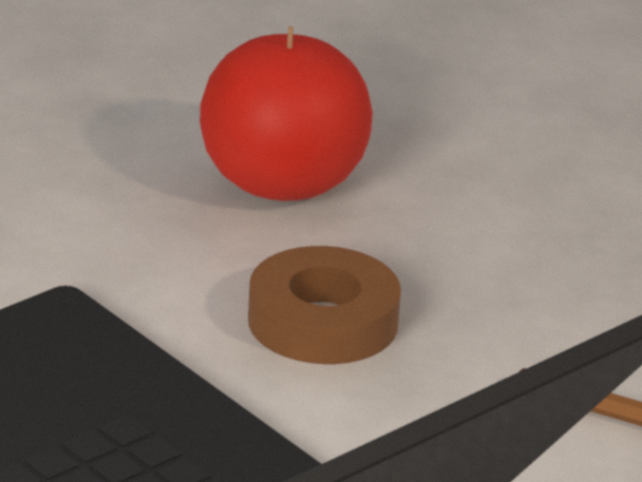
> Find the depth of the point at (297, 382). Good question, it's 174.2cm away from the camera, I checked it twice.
Based on your figure, 174.2cm.
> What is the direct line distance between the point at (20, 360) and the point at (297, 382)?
It comes to 14.5cm.
